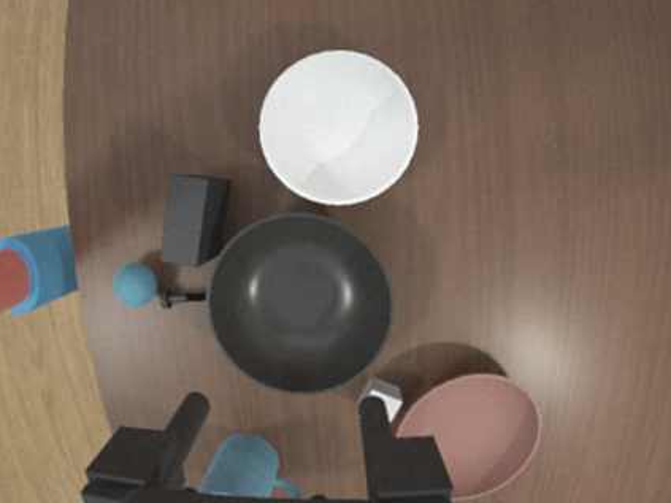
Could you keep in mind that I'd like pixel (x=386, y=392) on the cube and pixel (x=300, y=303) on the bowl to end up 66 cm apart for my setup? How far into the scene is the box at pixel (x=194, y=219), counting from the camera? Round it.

32 cm.

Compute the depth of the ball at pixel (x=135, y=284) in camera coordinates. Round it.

37 cm.

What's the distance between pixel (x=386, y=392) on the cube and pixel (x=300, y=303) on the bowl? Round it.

12 cm.

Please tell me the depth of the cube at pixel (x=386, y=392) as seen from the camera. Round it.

39 cm.

